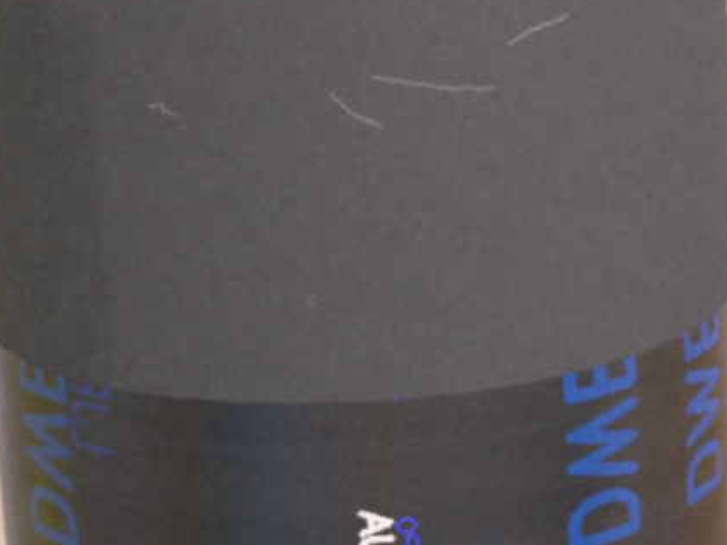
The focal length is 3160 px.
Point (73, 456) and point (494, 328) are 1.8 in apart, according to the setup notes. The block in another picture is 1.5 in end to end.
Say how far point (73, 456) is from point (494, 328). No need to estimate: it's 1.8 in.
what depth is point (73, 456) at The depth is 12.5 in.
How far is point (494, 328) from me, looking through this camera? Depth: 11.9 in.
